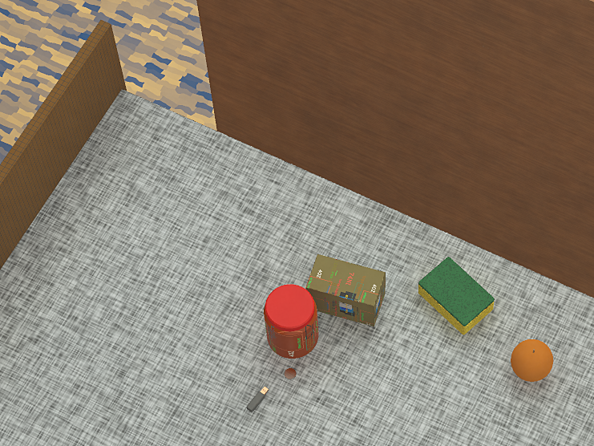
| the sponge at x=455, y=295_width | 0.08 meters |
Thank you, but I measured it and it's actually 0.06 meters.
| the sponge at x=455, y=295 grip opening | 0.06 meters |
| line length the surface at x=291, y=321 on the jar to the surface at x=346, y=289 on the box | 0.09 meters |
